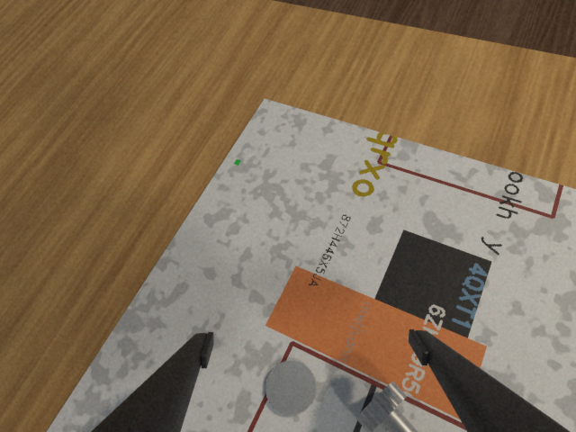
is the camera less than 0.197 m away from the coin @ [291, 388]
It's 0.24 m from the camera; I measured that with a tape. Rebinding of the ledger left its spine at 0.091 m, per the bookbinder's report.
nope

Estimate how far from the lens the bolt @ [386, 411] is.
roughly 0.207 m

